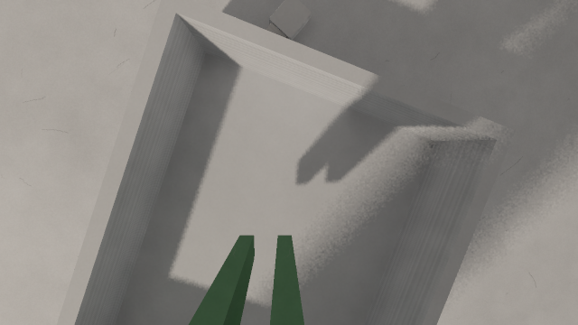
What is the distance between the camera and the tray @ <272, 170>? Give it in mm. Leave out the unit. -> 145
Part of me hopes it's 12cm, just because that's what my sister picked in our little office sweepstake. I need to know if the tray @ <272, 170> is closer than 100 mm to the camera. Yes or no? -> no
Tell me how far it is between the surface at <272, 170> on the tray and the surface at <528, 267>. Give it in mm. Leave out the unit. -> 193
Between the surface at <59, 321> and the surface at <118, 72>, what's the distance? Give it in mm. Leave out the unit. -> 128
